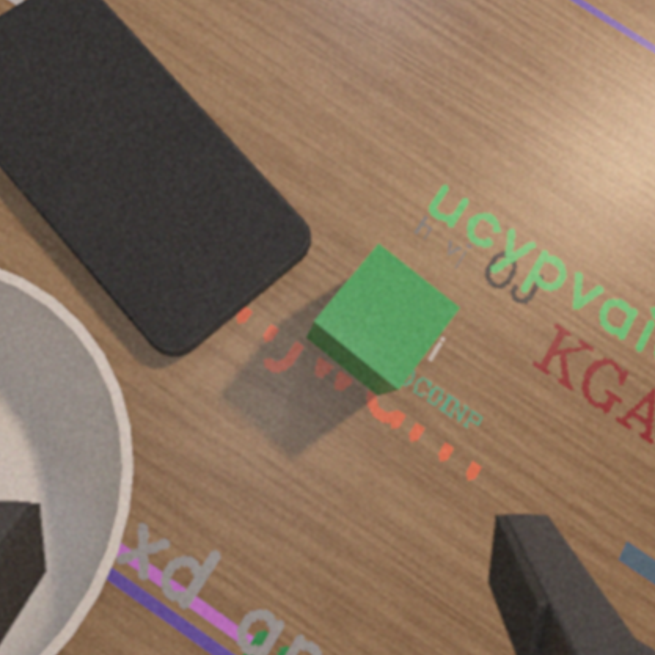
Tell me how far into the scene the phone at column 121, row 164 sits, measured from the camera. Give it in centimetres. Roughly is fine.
21
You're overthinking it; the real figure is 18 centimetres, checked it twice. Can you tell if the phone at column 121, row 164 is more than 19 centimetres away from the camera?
No.
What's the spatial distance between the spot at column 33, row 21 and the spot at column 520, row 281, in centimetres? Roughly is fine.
18
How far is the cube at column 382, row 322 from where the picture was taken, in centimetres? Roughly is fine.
16
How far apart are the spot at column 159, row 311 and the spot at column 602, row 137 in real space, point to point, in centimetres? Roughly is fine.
17
